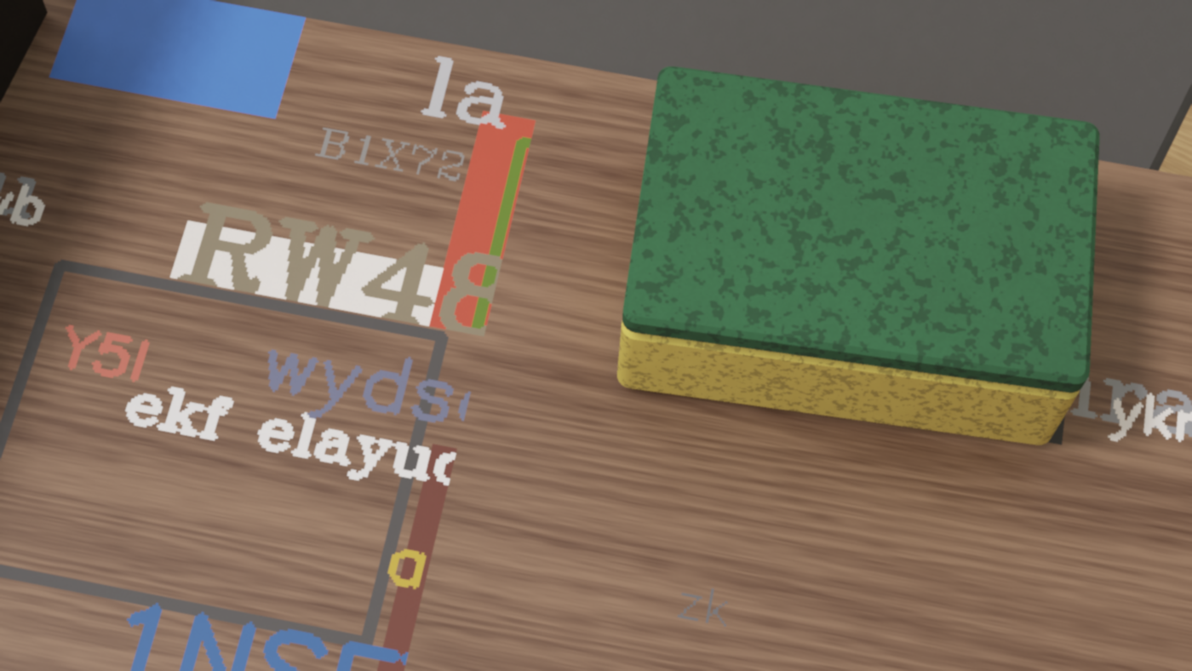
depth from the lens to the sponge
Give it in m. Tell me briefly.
0.377 meters.
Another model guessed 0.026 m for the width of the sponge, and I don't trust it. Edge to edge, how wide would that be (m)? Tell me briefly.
The sponge: about 0.085 meters.
